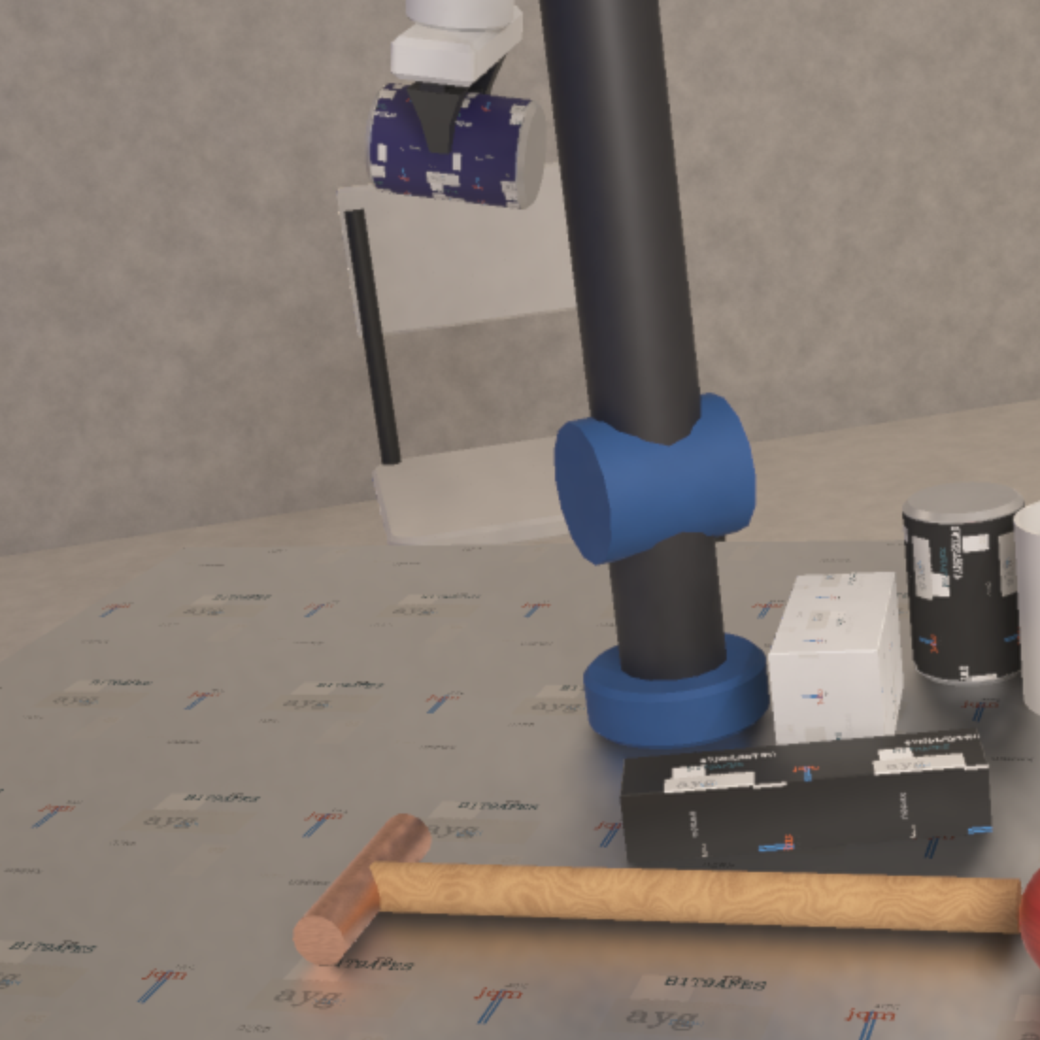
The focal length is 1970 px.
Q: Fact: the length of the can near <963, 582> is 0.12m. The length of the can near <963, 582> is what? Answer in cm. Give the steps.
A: Real span = 12.0 cm, as given
There's nothing to calculate: the length is 12.0 cm.
